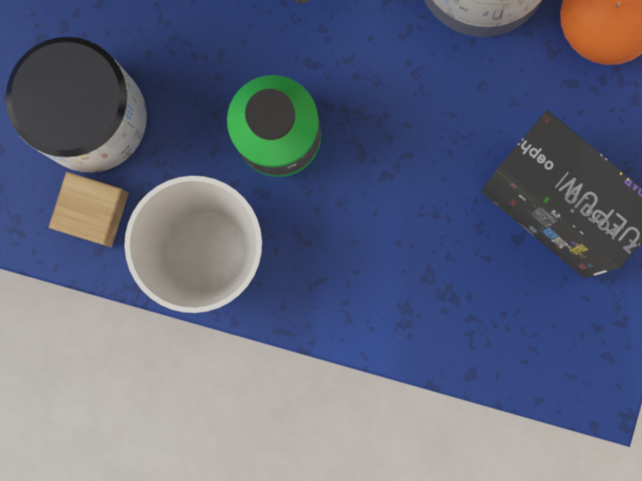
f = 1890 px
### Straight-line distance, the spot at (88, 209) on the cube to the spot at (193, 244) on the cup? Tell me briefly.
About 7.5 centimetres, straight-line.

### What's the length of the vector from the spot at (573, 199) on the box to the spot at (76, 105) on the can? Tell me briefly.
Estimated: 30.8 centimetres.

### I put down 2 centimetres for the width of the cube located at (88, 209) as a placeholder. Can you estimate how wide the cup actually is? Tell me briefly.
Maybe 8.3 centimetres.

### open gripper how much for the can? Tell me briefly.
7.2 centimetres or so.

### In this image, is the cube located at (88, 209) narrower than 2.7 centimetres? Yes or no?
no

